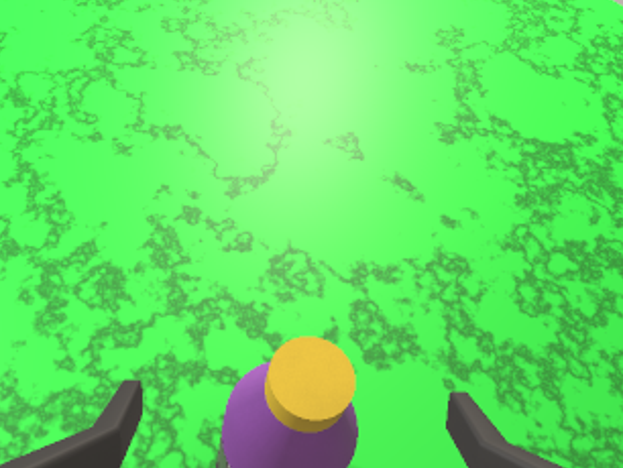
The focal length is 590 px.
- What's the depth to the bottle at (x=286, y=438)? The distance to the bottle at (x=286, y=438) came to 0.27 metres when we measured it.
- 0.27 metres
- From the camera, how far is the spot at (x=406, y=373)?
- about 0.494 metres
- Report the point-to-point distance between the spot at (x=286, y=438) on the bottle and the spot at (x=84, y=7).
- about 0.633 metres
